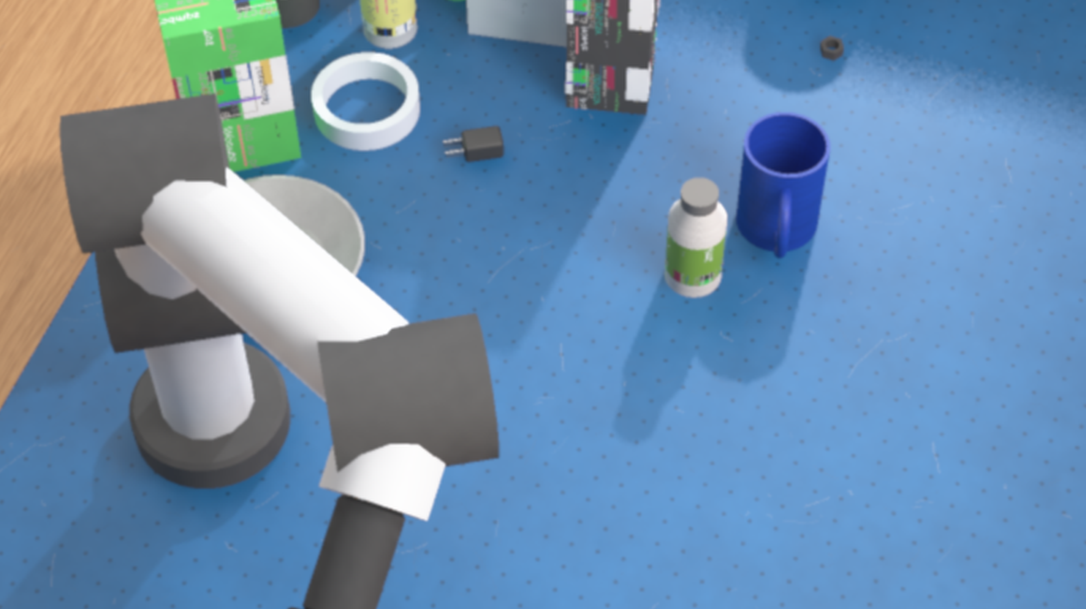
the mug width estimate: 0.07 metres
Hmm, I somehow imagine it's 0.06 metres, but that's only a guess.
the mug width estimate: 0.07 metres
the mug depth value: 1.66 metres
